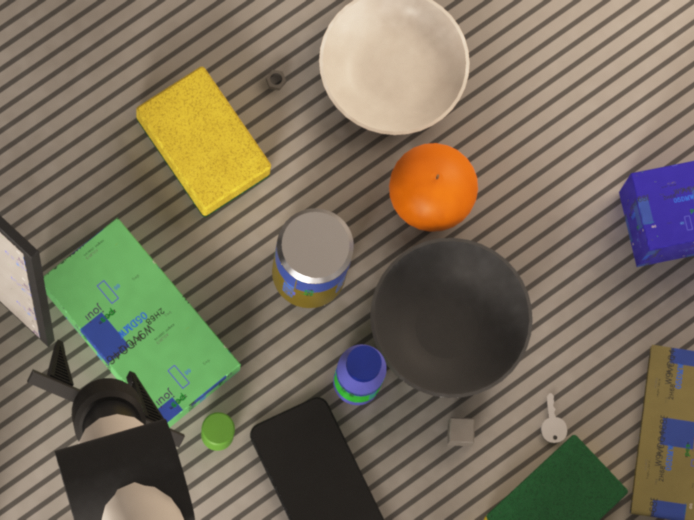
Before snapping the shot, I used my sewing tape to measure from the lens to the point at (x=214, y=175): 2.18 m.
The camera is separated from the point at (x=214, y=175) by 2.18 m.
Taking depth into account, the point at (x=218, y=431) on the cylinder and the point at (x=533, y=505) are 0.22 m apart.
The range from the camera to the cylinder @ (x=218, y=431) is 2.14 m.
